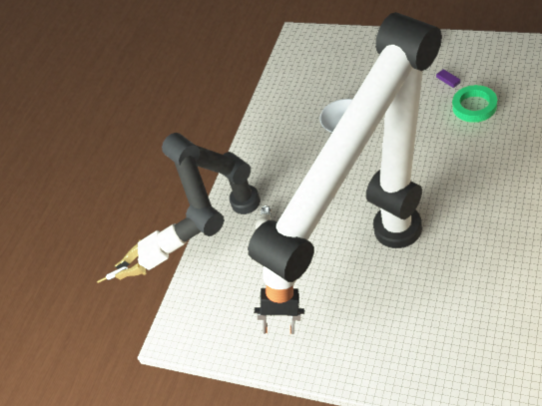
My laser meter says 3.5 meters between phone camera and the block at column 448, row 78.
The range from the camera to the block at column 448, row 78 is 3.5 meters.
